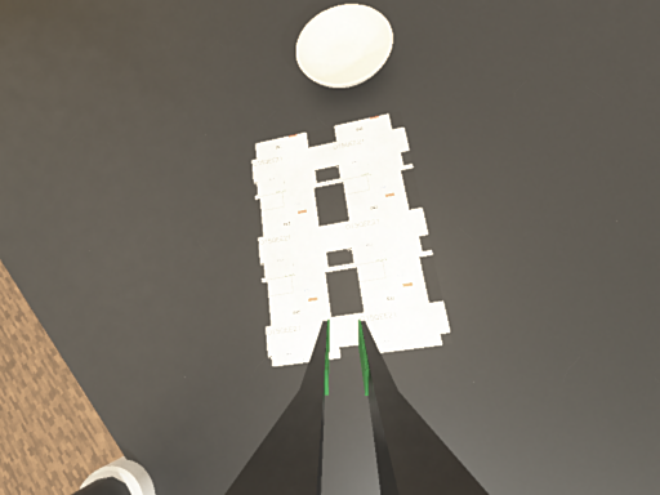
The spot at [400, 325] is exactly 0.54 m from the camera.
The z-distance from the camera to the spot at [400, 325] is 0.54 m.
